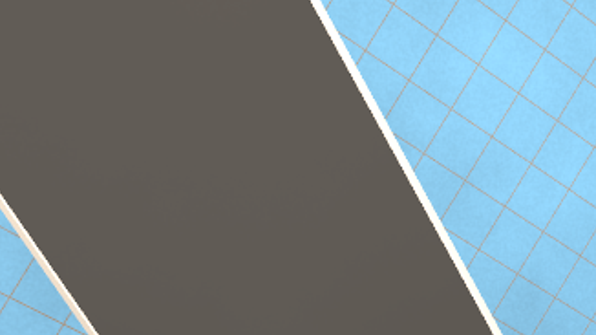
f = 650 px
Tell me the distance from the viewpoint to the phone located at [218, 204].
Approx. 128 millimetres
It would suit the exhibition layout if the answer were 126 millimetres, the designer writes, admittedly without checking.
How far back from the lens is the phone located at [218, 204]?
Approx. 128 millimetres
